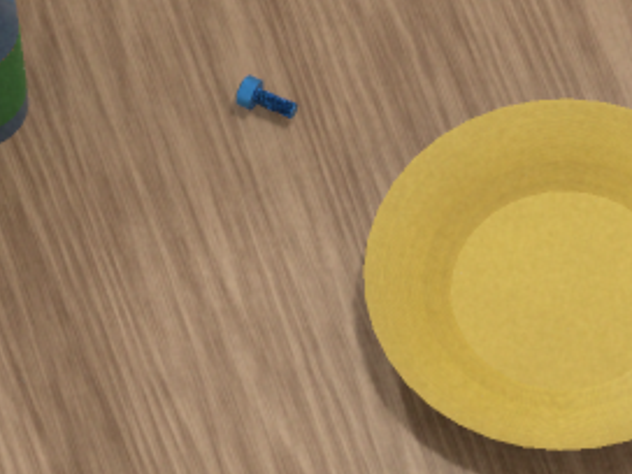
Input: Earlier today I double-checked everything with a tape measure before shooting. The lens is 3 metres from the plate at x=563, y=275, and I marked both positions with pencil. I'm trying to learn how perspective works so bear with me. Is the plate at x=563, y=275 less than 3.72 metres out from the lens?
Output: yes
